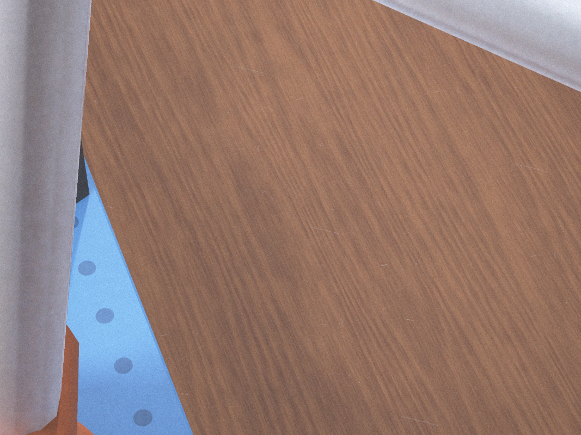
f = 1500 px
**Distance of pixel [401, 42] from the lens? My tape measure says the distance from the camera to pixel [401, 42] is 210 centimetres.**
Based on your figure, 210 centimetres.

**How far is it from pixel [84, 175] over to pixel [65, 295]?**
Straight line: 38.5 centimetres.

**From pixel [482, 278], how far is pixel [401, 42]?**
Straight line: 40.5 centimetres.

